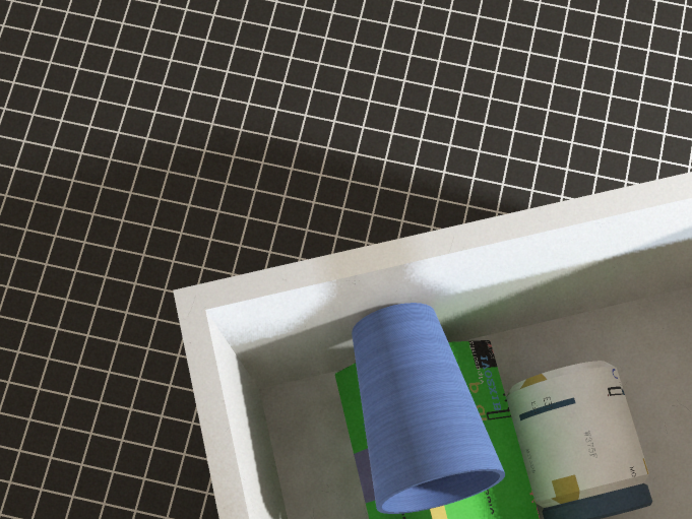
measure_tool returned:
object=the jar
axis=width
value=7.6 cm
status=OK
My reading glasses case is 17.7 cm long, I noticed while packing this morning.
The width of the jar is 7.6 cm.
